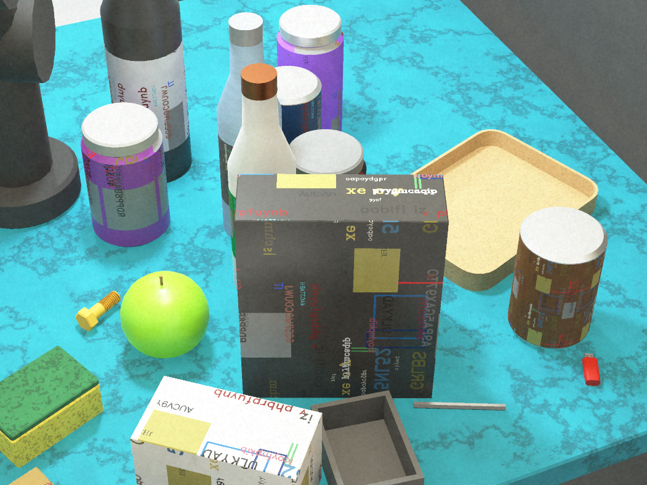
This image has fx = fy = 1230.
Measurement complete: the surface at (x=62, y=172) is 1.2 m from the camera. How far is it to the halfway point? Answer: Going by the figure you gave, it's 0.6 m.
